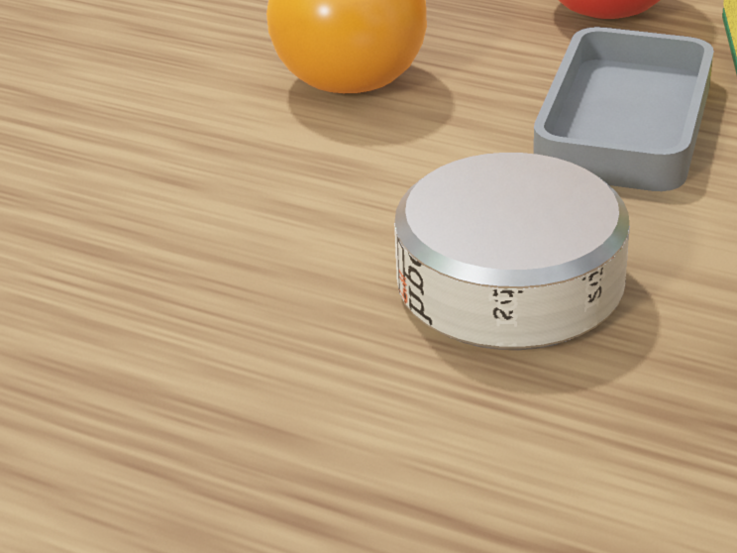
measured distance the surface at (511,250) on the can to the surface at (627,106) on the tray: 0.171 meters
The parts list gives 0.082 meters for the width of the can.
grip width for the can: 0.082 meters
